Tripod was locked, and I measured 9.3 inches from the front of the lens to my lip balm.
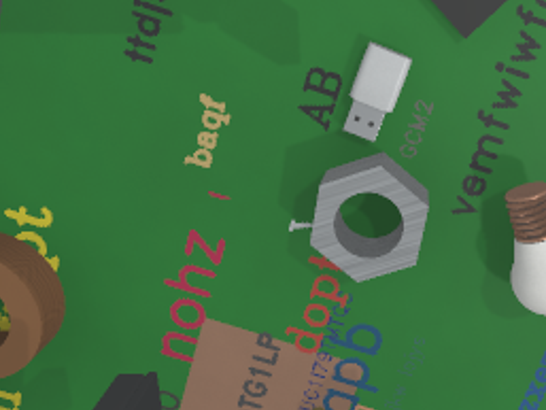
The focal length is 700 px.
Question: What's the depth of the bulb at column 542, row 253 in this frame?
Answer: 9.1 inches

